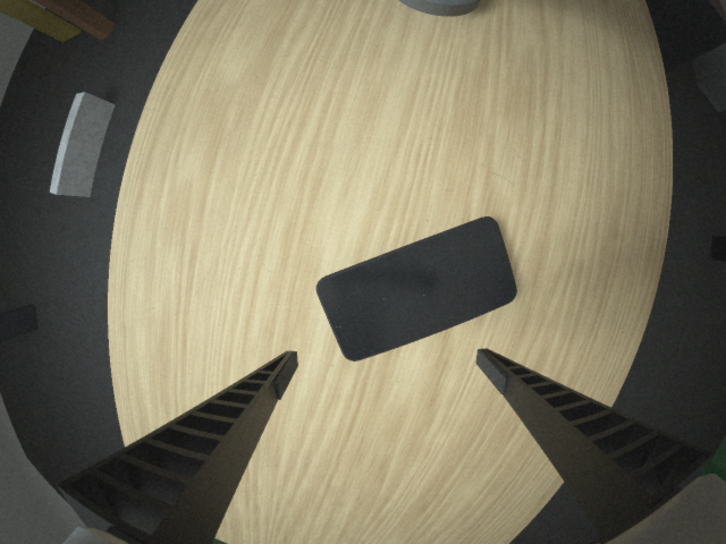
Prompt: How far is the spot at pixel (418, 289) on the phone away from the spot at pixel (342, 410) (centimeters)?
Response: 12.3 centimetres.

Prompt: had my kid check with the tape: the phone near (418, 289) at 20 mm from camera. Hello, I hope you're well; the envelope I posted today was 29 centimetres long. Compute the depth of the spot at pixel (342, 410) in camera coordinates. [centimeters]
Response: 22.7 centimetres.

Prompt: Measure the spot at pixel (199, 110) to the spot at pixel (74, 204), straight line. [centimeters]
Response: 156.6 centimetres.

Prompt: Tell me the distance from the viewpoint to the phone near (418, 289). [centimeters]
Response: About 20.3 centimetres, going by the photo. Is 20 mm a typo?

